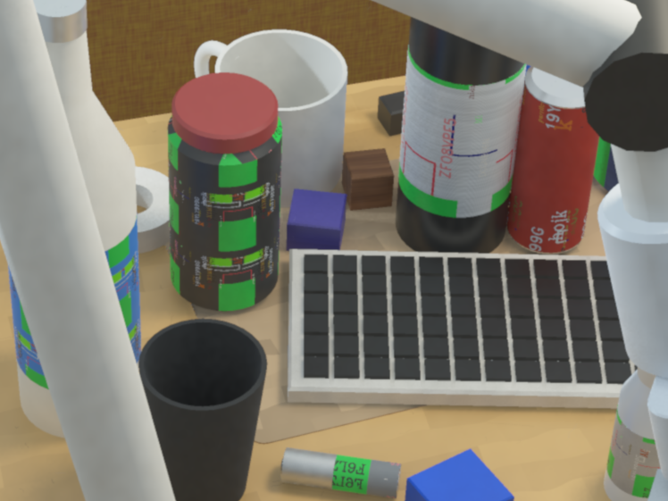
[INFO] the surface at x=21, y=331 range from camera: 1.27 m.
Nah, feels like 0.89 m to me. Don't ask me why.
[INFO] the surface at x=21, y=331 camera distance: 1.27 m.
